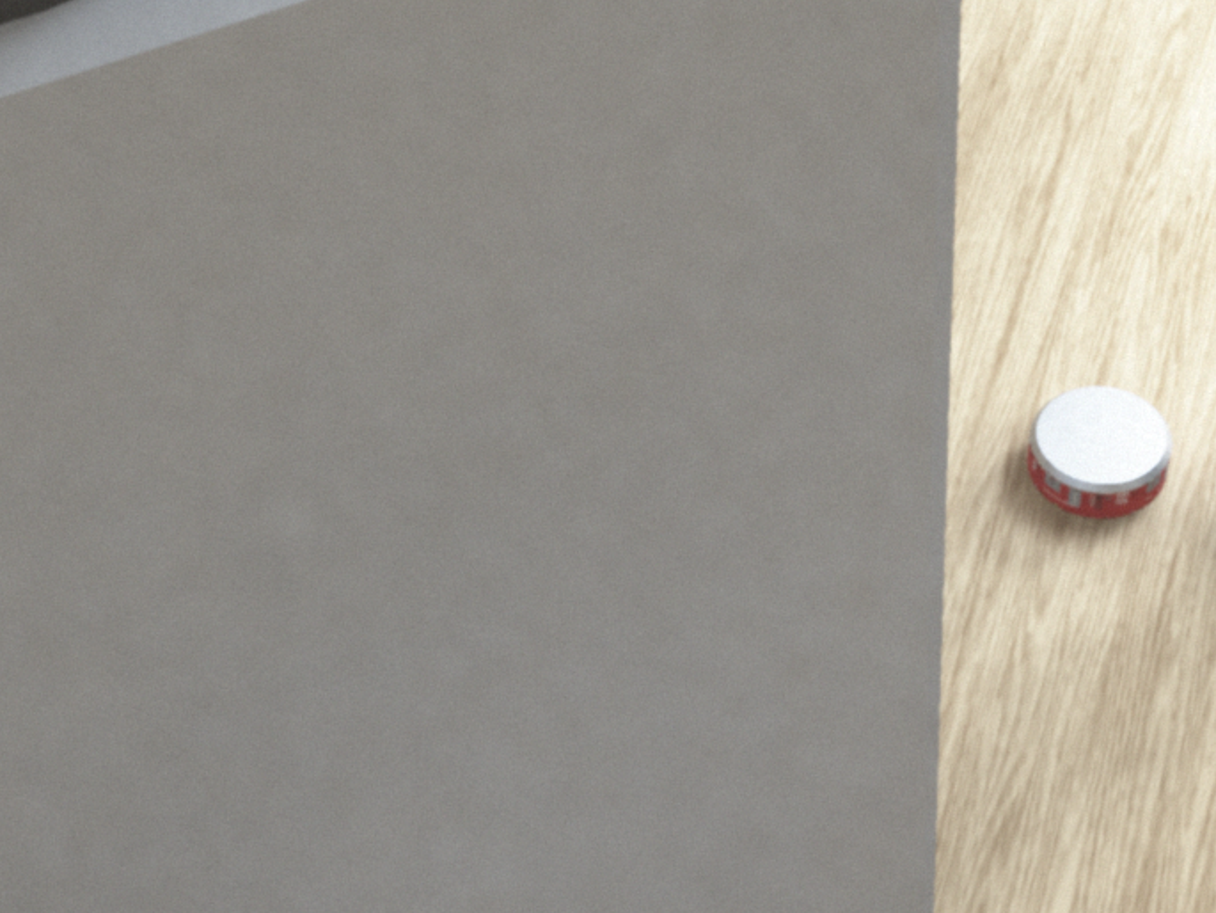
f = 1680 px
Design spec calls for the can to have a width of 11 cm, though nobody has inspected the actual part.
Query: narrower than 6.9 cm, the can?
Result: No
